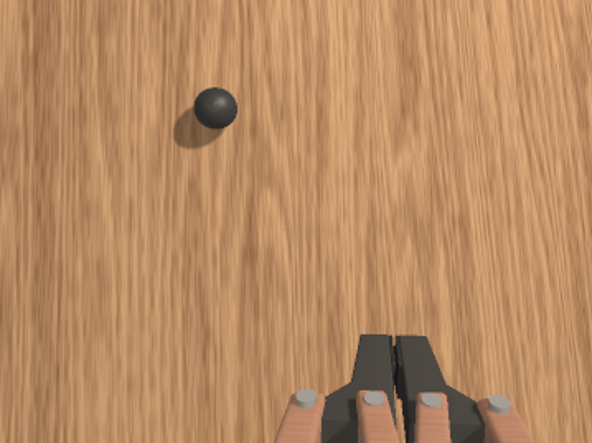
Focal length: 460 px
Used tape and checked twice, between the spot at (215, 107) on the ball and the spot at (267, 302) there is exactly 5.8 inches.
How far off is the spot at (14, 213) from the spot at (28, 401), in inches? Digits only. 4.9
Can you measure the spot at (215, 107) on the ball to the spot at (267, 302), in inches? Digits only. 5.8
